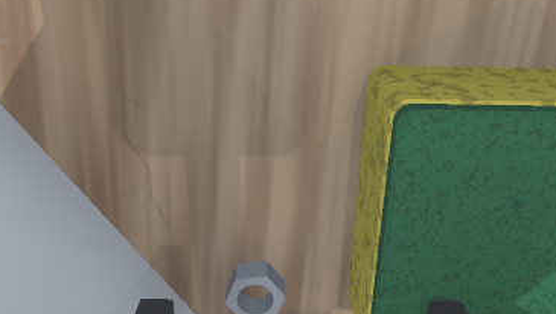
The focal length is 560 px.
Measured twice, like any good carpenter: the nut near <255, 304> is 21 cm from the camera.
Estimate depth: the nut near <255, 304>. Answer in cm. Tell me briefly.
The camera is 21 cm from the nut near <255, 304>.
